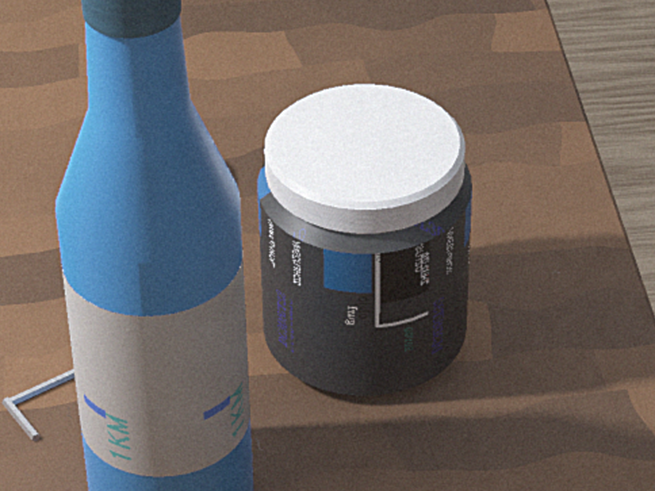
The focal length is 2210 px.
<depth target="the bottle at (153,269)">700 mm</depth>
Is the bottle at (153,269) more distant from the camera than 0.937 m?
No
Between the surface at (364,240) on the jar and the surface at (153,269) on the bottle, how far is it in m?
0.115 m
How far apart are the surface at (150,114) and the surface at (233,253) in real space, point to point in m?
0.064 m
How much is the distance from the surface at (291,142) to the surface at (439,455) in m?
0.129 m
